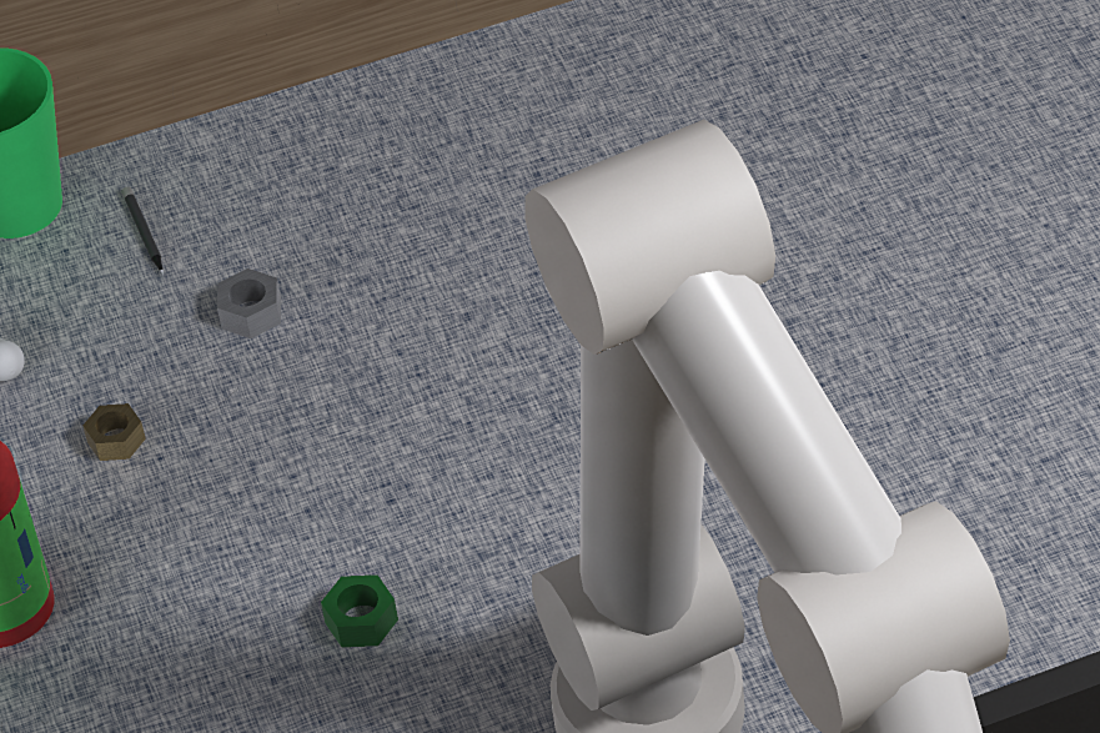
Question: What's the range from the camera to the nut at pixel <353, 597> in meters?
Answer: The nut at pixel <353, 597> has a depth from the camera of 2.19 metres.

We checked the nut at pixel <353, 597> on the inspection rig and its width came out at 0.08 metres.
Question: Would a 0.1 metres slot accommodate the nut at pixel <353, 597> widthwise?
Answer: yep

